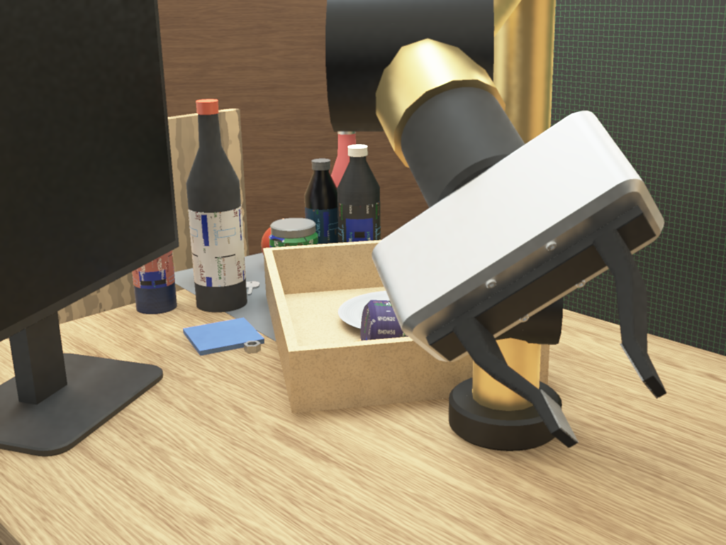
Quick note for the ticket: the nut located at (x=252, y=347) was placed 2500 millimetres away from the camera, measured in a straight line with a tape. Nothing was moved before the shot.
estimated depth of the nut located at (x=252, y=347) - 2500 millimetres
